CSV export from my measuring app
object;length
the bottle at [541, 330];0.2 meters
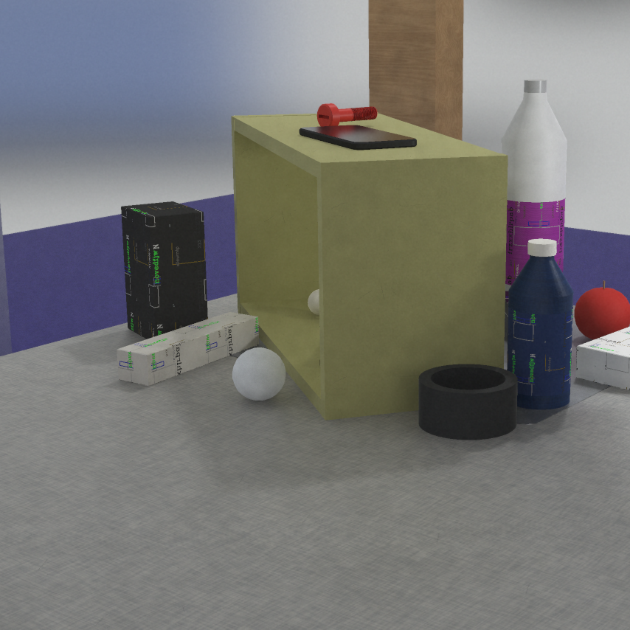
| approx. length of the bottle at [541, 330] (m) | 0.2 |
